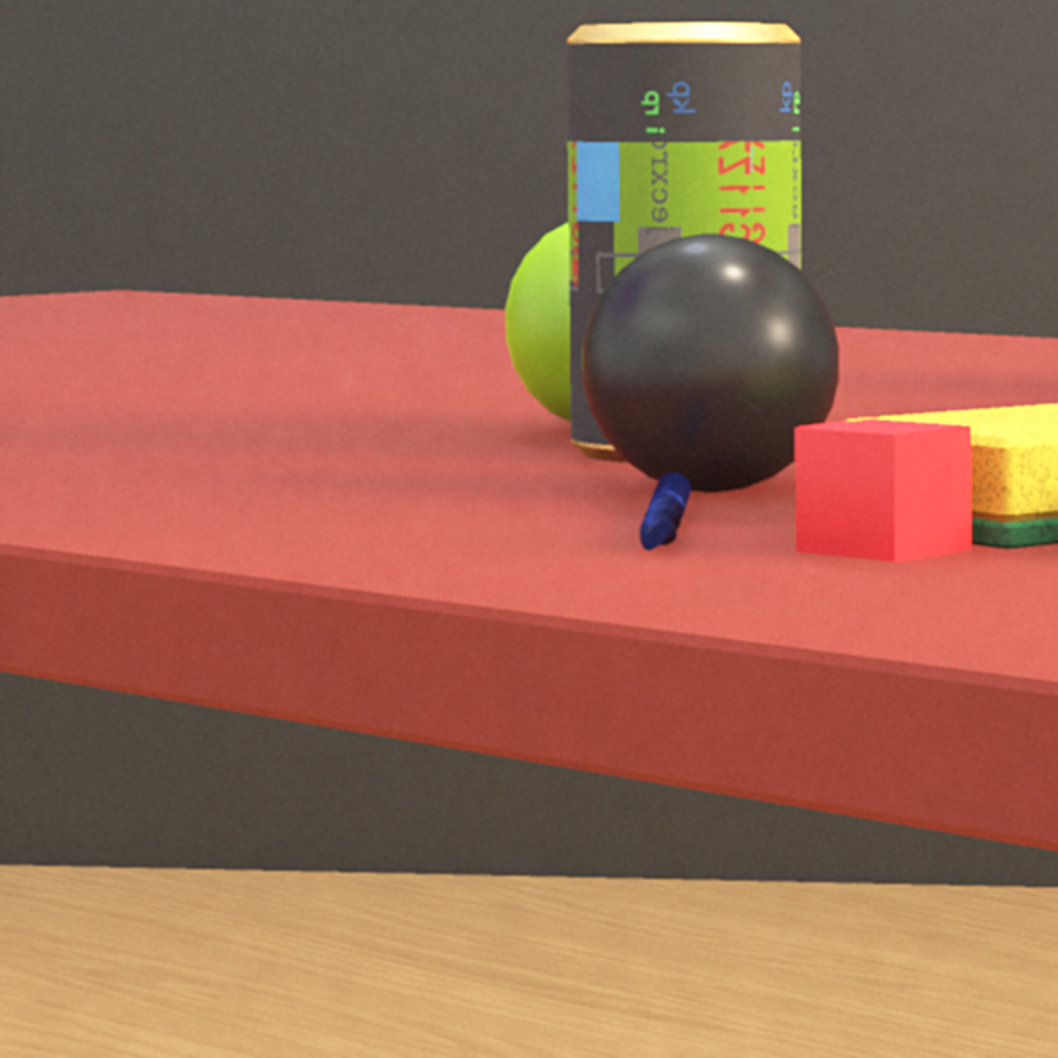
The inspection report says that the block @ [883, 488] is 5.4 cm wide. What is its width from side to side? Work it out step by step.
True span = 5.4 cm (as stated)
Answer: 5.4 cm
